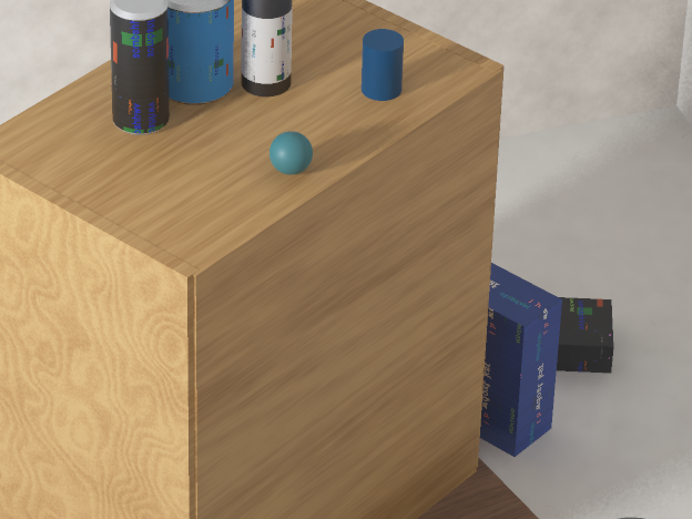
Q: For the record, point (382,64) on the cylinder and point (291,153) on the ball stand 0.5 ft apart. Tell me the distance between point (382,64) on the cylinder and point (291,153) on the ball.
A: 0.5 ft
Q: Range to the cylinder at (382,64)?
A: around 9.3 ft
